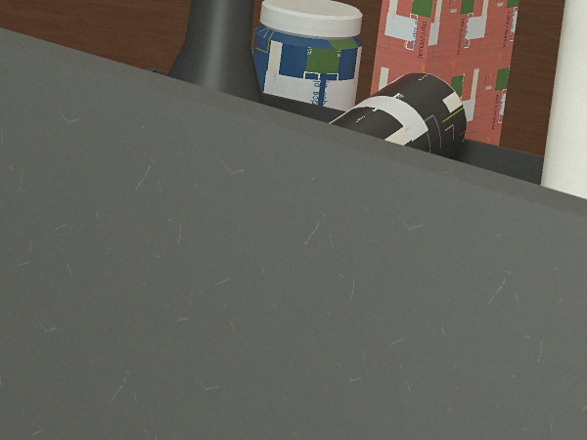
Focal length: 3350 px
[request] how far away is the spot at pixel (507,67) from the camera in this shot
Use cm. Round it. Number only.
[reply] 205
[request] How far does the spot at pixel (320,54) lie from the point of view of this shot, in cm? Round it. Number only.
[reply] 207
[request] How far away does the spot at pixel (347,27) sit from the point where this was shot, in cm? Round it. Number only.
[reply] 208
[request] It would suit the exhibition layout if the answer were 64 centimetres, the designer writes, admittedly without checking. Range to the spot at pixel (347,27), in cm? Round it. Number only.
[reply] 208
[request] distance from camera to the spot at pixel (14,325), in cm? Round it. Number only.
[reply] 109
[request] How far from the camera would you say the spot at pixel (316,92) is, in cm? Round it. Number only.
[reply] 207
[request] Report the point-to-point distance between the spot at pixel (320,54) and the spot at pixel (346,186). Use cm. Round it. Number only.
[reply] 107
